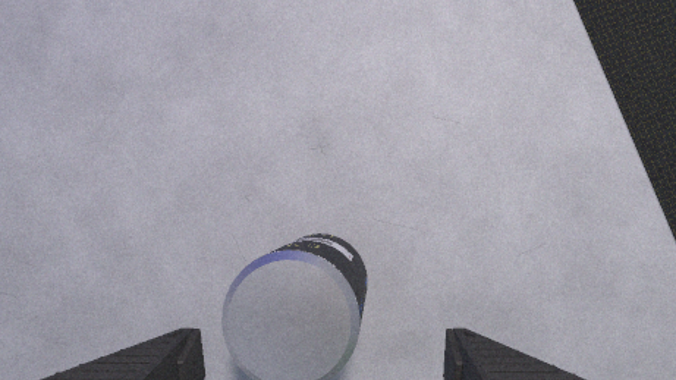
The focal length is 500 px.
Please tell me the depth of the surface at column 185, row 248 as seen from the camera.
36.3 cm

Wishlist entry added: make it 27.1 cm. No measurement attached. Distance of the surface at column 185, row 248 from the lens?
36.3 cm

